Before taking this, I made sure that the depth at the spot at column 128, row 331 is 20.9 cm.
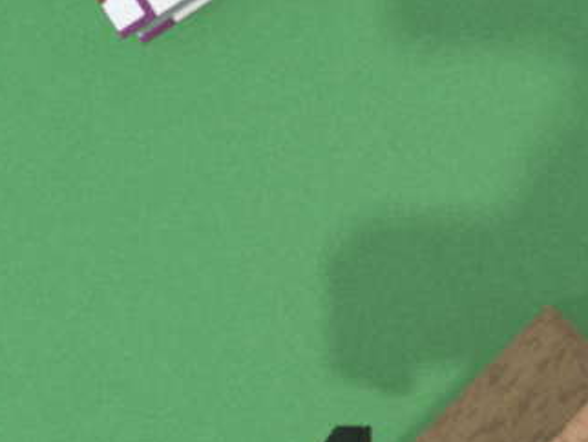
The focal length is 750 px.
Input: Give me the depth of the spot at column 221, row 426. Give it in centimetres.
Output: 20.6
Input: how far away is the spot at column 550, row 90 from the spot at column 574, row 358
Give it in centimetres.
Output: 7
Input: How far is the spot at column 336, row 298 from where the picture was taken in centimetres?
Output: 19.5
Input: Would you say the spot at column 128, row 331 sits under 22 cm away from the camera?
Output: yep
